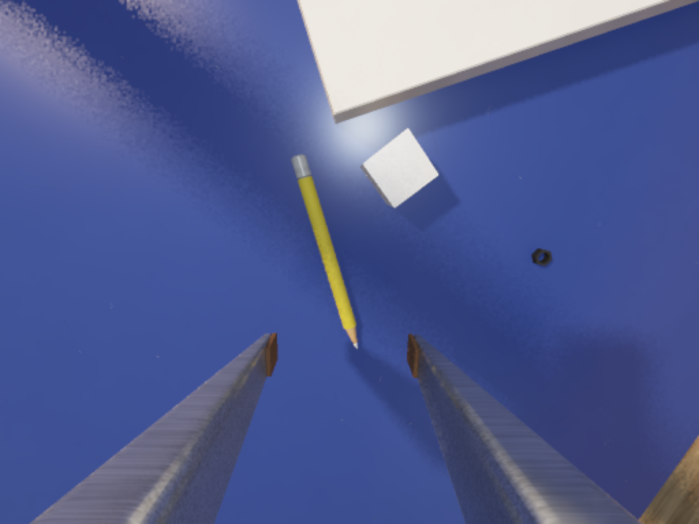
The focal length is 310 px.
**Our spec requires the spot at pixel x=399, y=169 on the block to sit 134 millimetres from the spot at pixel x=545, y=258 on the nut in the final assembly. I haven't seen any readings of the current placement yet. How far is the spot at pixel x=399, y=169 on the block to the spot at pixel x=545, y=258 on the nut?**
around 117 millimetres

